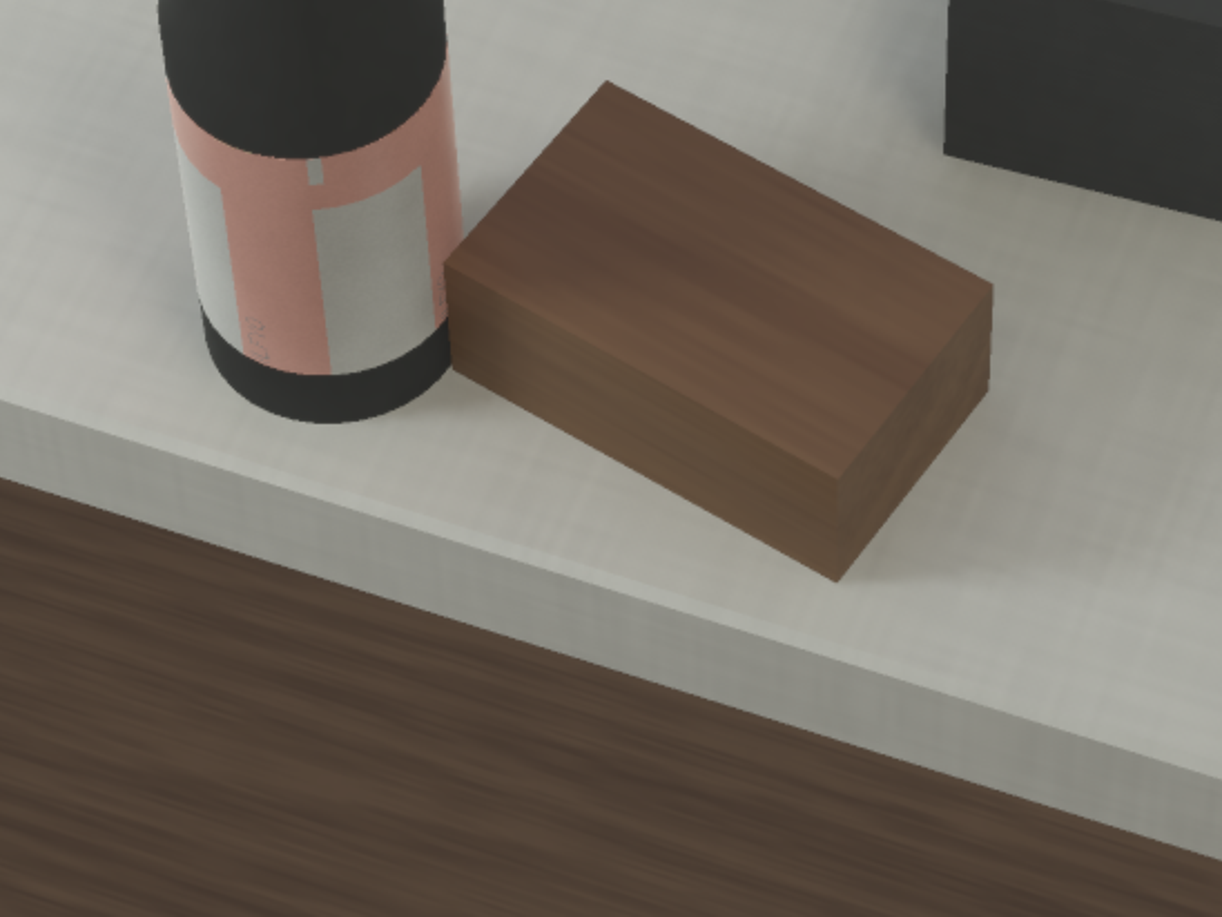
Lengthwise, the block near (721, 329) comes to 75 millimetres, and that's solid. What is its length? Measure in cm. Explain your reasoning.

True span ≈ 7.5 cm (given)
No estimate is needed, so the answer is 7.5 cm.
